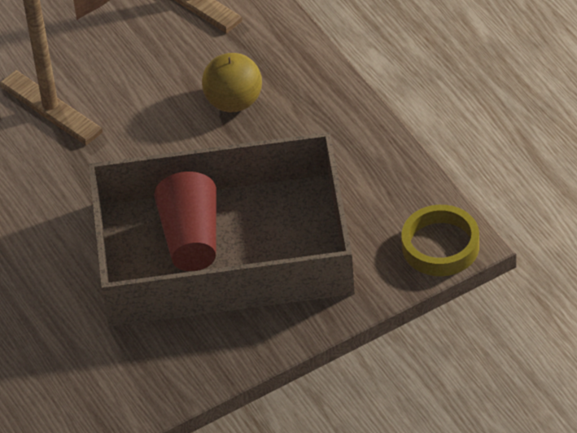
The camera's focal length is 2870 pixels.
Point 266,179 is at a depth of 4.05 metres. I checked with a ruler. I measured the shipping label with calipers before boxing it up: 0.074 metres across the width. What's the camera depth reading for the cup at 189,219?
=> Roughly 3.92 metres
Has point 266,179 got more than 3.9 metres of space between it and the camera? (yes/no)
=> Yes
